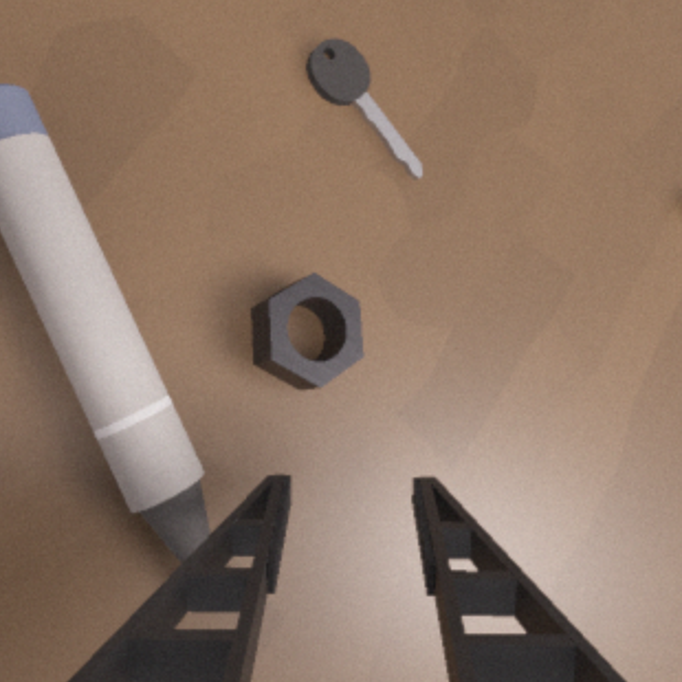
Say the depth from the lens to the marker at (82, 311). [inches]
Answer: 5.7 in
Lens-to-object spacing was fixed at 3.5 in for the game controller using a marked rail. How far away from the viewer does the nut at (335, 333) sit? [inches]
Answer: 7.2 in
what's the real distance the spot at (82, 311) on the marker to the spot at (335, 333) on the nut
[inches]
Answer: 2.6 in
